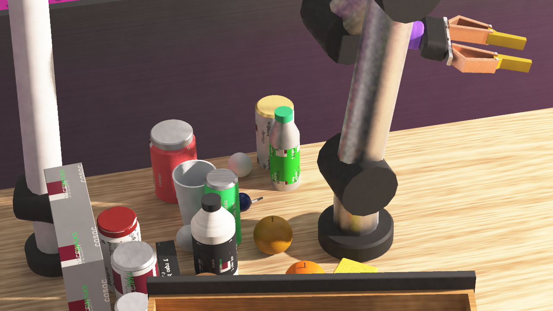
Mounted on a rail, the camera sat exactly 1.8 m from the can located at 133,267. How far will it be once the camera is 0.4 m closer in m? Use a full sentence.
Going by the figure you gave, it's 1.4 m.

